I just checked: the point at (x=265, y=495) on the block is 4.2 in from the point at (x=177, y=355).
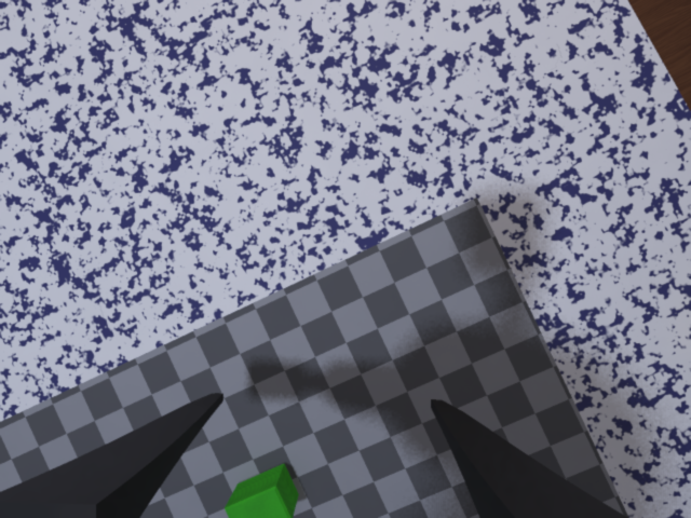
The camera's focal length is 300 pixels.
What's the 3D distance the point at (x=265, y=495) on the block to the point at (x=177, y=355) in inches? 4.2 in.
